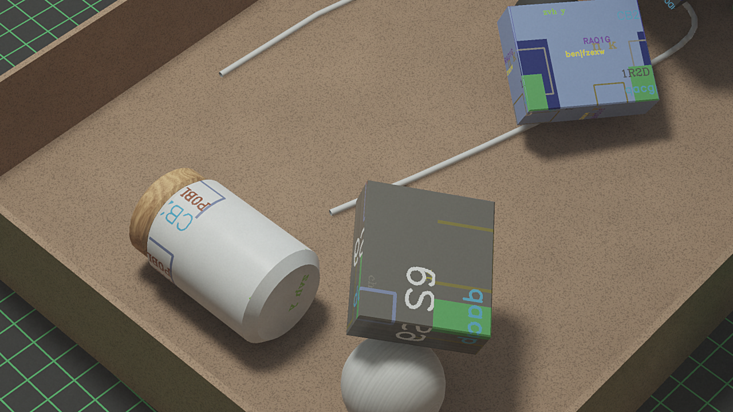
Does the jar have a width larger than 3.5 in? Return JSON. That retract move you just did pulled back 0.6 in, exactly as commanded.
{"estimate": false}
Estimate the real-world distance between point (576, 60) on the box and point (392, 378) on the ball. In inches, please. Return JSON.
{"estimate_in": 10.6}
